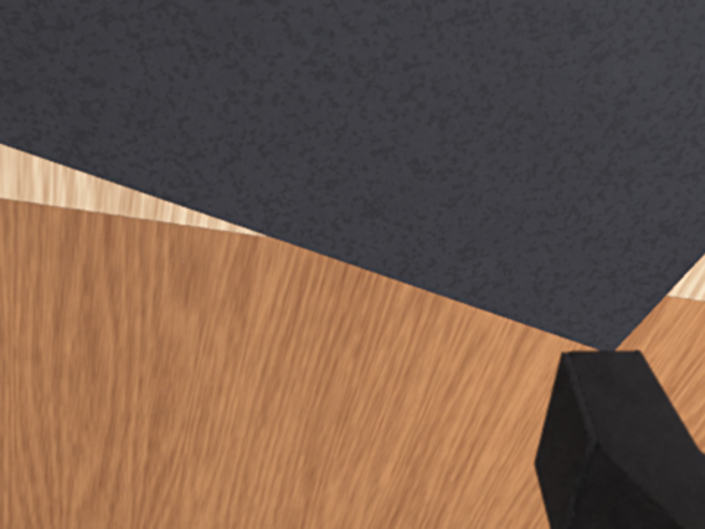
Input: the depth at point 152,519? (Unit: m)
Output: 1.653
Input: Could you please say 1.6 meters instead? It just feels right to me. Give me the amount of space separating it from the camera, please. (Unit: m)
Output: 1.653
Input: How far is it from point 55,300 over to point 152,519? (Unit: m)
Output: 0.572
